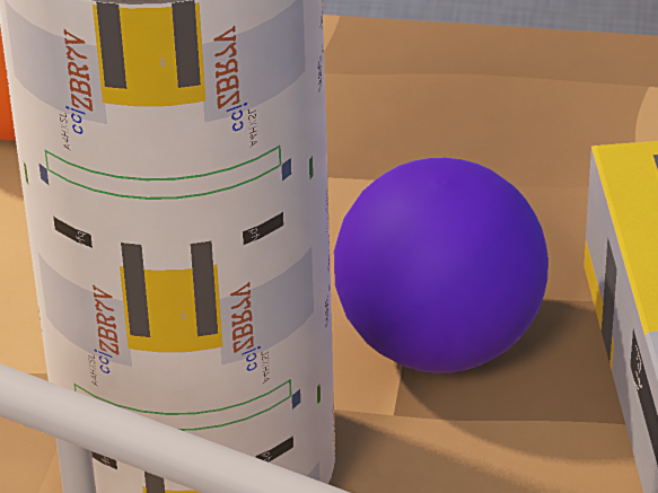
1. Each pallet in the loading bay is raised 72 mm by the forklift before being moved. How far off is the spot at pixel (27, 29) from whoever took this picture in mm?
389
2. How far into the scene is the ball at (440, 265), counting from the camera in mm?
470
